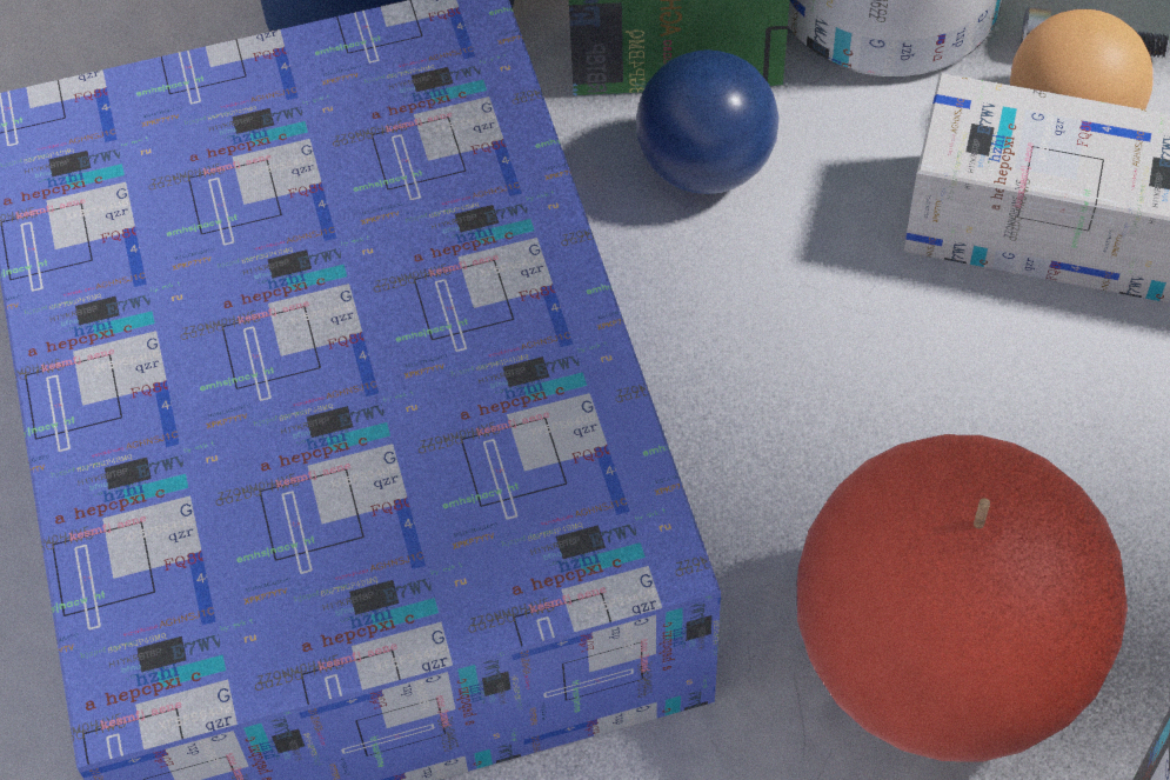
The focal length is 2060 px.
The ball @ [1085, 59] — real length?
3.9 cm

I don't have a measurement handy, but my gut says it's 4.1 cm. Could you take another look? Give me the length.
3.9 cm

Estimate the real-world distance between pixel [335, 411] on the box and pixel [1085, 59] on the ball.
25.1 cm

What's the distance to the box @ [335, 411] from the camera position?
51.8 cm

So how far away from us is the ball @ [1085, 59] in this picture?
61 cm

